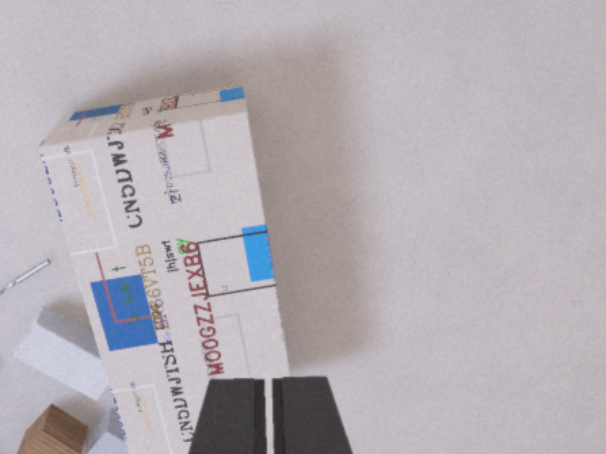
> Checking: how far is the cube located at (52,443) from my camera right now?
The depth is 0.473 m.
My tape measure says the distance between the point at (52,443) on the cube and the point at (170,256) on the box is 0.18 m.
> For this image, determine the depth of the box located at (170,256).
The camera is 0.386 m from the box located at (170,256).
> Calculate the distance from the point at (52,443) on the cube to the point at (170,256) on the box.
Straight line: 0.18 m.
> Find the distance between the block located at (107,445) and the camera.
0.478 m.
